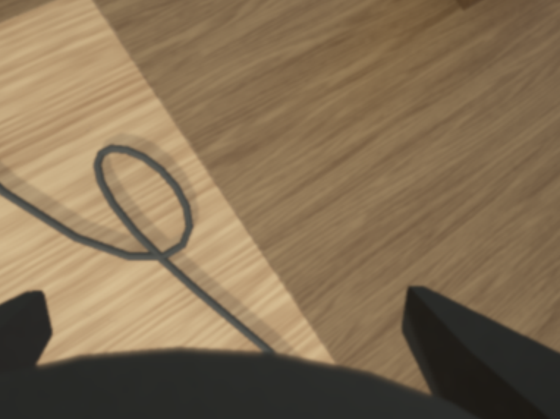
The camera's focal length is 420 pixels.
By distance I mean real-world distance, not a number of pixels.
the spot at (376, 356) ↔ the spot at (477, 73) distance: 101 cm.
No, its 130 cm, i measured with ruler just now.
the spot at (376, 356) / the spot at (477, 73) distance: 130 cm.
